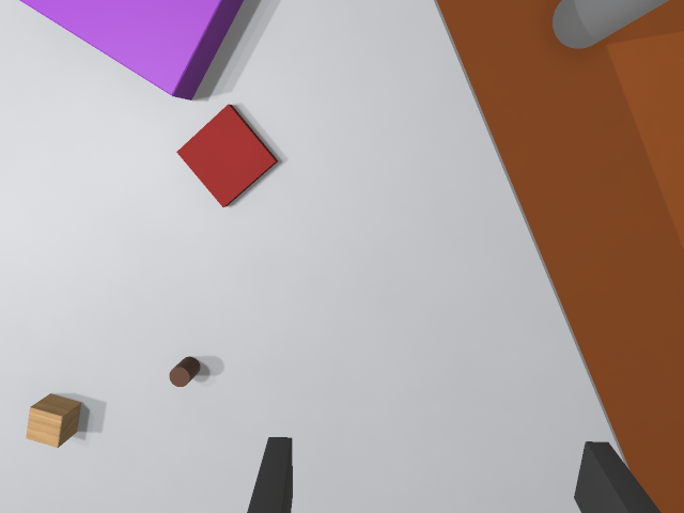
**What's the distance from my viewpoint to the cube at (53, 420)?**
Approximately 44.3 centimetres.

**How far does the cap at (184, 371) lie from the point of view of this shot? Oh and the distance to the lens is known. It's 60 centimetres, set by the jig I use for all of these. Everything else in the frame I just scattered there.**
No need to estimate: it's 60 centimetres.

